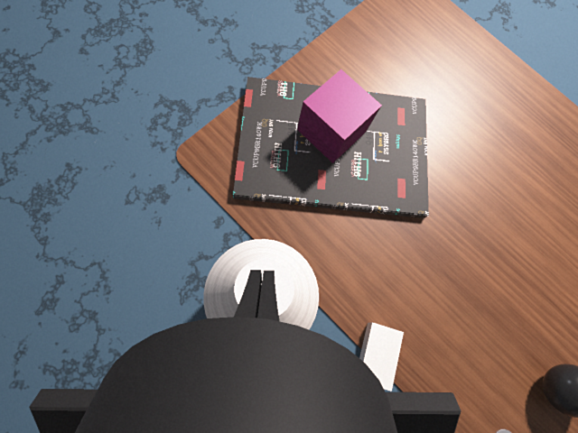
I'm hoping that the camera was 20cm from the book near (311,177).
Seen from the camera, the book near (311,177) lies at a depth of 36cm.
